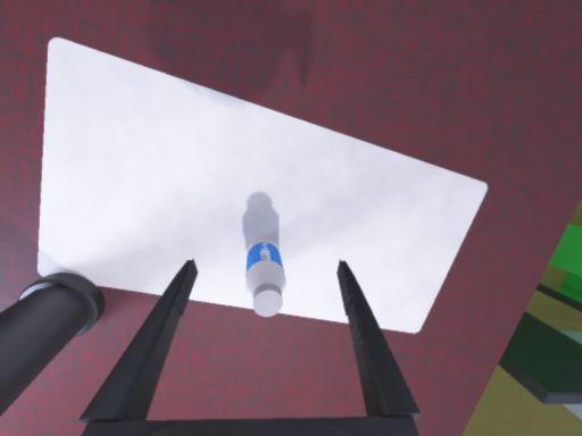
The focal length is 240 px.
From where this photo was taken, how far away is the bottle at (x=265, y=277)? 24.8 cm
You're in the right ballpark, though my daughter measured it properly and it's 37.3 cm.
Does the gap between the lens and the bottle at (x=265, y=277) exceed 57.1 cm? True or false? False
